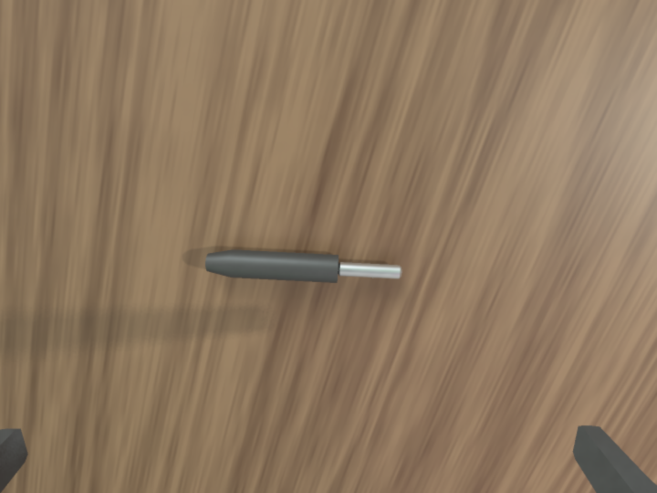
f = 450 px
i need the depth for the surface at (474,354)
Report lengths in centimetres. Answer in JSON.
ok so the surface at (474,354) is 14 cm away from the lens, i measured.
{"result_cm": 14}
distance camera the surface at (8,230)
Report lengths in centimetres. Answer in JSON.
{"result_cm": 13.3}
